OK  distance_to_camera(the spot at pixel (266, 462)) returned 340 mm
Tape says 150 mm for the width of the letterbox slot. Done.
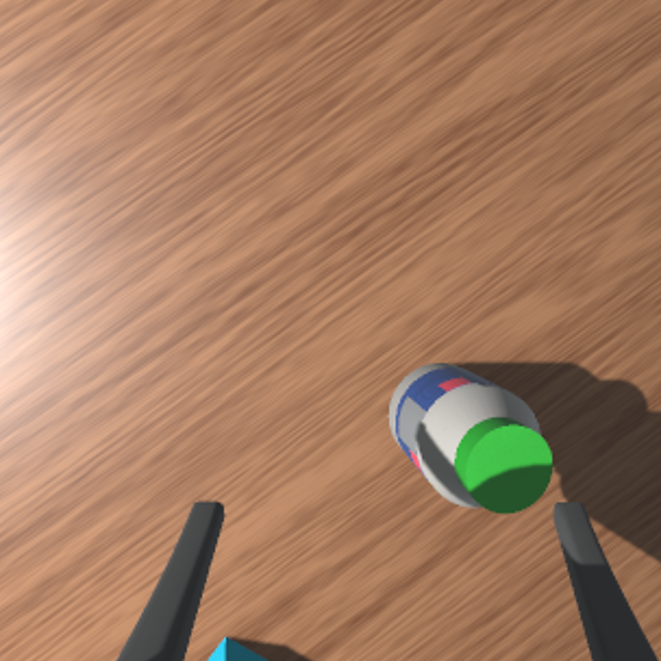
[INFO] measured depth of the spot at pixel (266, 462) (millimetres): 340
